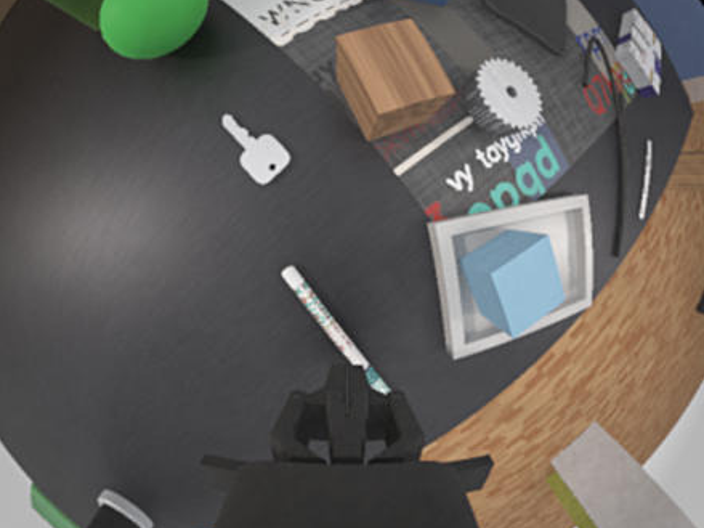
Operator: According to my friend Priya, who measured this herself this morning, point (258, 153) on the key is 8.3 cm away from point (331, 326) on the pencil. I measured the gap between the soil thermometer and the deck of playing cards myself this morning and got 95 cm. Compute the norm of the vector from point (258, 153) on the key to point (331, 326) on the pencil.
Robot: 8.3 cm
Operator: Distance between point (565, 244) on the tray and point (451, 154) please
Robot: about 8.3 cm
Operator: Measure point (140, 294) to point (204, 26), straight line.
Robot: about 15.2 cm
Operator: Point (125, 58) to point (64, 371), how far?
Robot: about 23.5 cm
